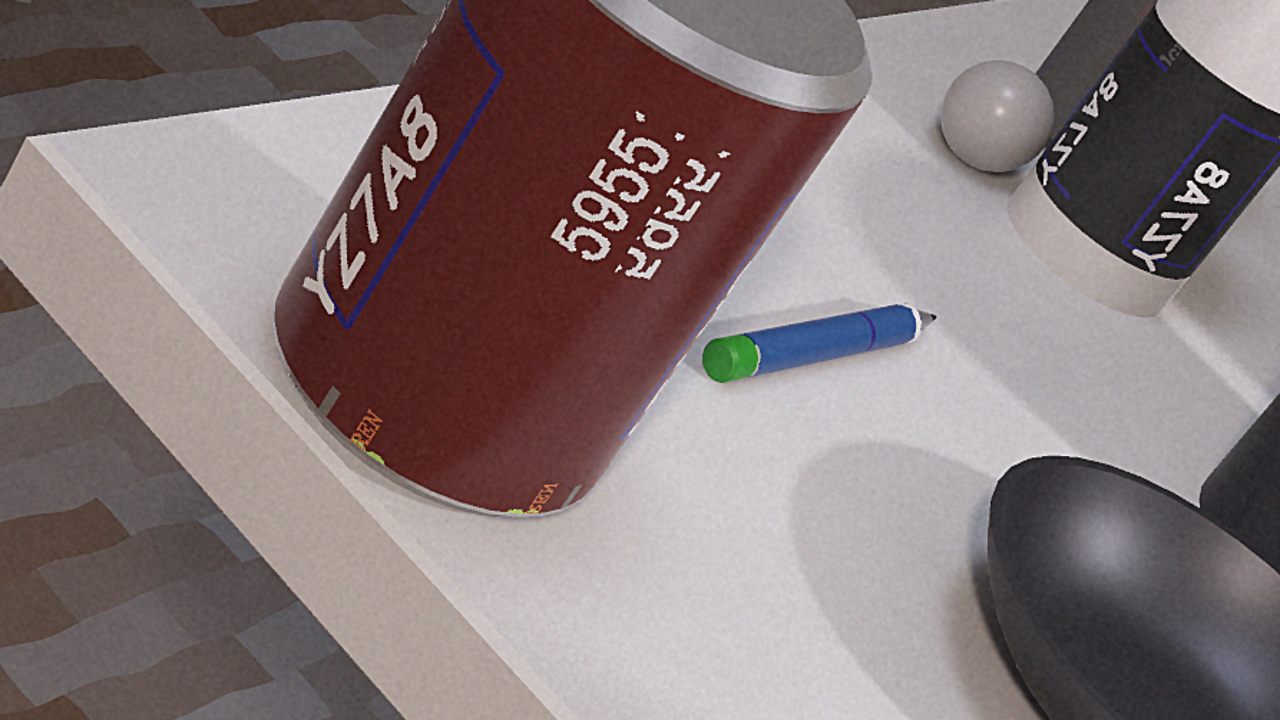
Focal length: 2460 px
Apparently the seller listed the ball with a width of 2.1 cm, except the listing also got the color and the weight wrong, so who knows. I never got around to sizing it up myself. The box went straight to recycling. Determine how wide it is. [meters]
0.032 m
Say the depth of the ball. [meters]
0.712 m
